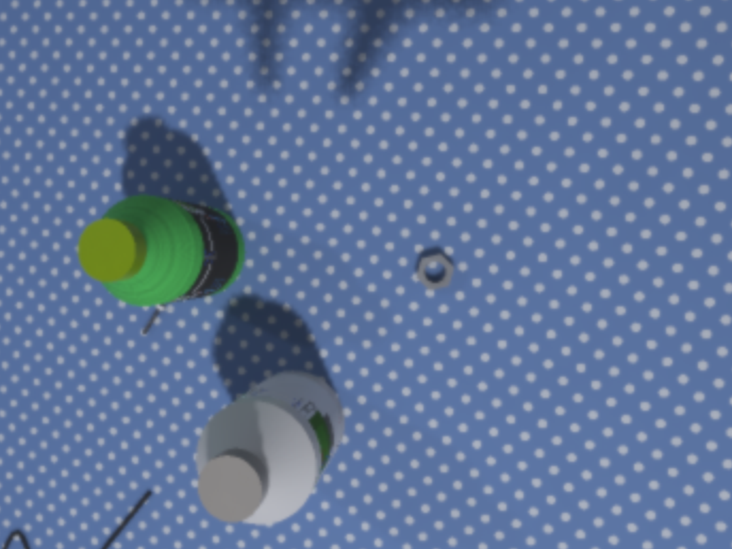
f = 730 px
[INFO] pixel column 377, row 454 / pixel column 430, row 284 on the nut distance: 110 mm
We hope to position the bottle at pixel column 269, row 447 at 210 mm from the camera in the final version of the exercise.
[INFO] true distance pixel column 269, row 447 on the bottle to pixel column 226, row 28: 269 mm
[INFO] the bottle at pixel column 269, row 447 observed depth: 342 mm
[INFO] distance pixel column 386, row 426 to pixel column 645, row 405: 144 mm
